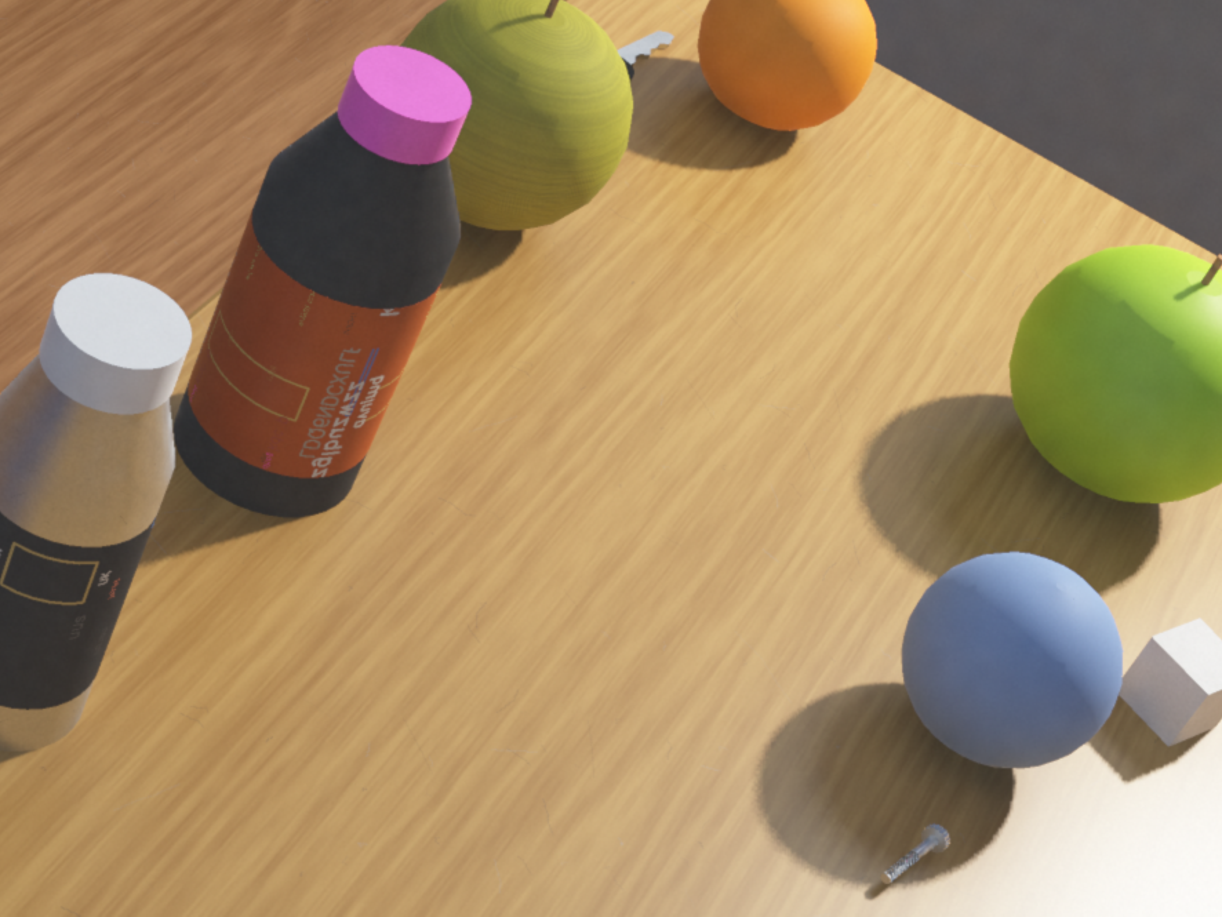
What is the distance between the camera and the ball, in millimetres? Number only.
696
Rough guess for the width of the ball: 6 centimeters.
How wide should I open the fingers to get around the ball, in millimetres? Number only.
55
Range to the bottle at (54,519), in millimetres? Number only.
585
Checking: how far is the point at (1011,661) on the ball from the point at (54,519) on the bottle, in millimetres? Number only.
261
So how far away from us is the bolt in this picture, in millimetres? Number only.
697
